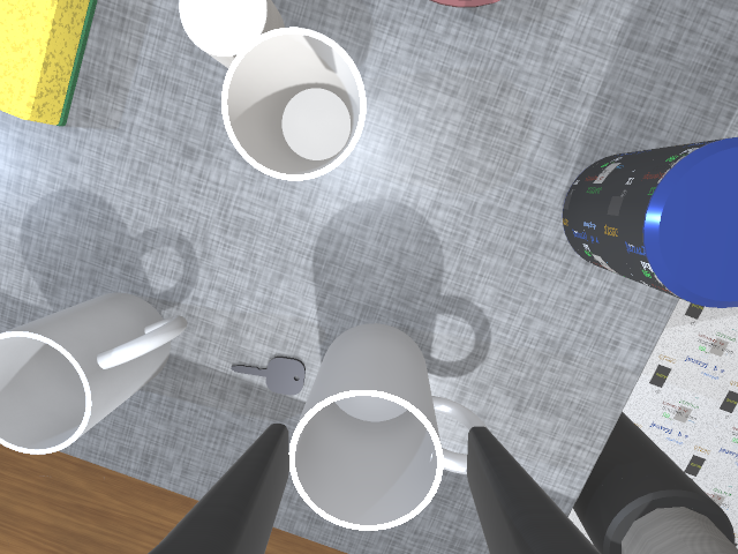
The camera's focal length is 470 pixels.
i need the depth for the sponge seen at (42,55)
approx. 276 mm
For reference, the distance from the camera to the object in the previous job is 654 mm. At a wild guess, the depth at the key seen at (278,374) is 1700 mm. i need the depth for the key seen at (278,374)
approx. 338 mm
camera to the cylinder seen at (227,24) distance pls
approx. 257 mm
